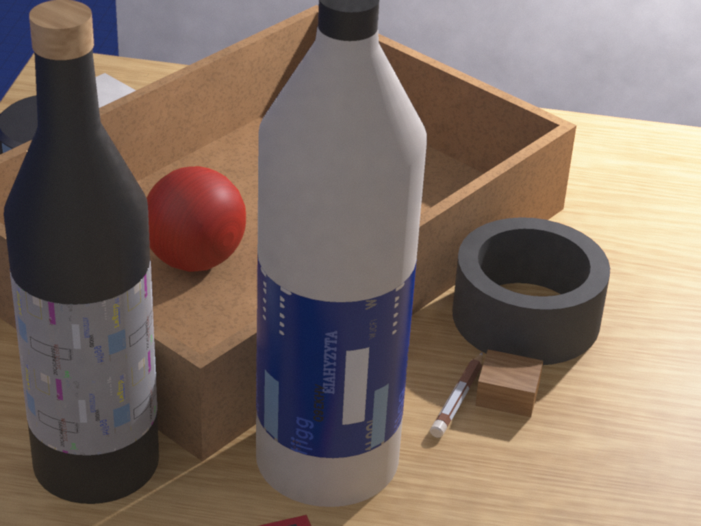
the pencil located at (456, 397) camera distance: 96 centimetres
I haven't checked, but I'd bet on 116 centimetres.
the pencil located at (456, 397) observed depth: 96 centimetres
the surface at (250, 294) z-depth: 105 centimetres
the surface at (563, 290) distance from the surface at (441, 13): 54 centimetres
